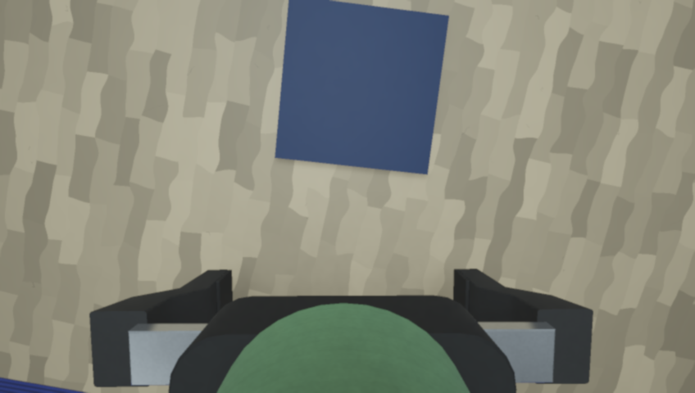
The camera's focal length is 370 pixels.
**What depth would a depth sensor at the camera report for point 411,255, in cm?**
20.8

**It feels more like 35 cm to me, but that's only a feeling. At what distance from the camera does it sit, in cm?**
20.8

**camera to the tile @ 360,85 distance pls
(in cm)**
19.3

